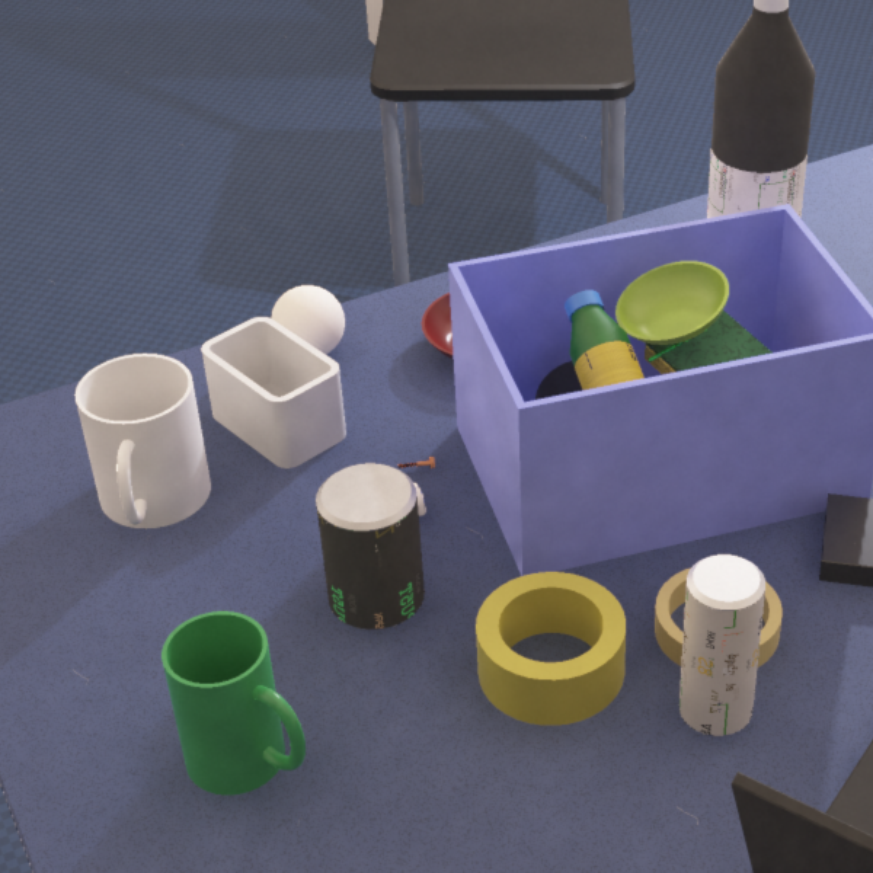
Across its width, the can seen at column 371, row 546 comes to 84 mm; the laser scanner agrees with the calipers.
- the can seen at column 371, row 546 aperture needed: 84 mm.
